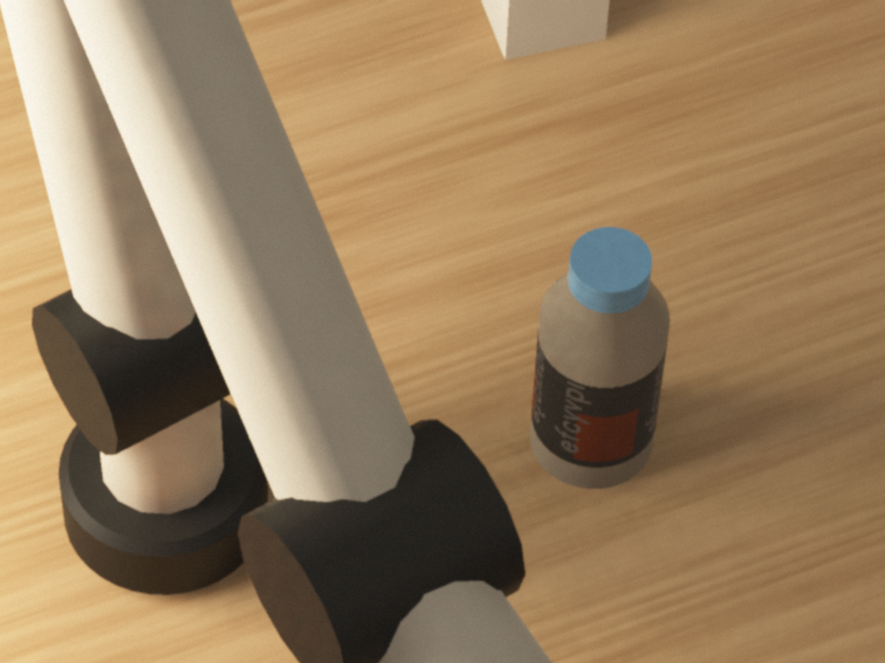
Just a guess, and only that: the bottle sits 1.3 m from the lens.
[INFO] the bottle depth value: 1.22 m.
